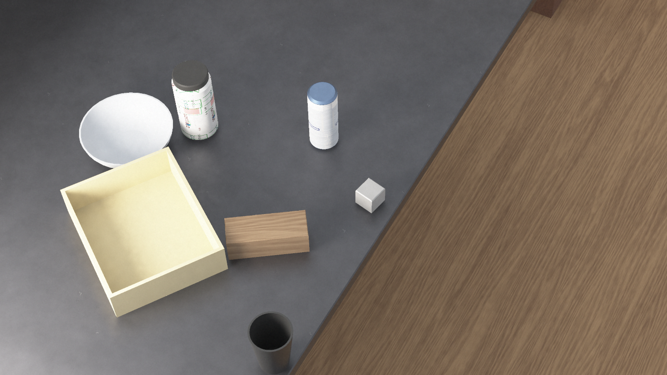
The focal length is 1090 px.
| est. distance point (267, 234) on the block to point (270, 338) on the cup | 0.6 feet |
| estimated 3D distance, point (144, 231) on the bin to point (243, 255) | 0.6 feet |
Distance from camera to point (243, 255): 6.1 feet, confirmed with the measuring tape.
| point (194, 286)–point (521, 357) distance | 3 feet |
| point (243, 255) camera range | 6.1 feet |
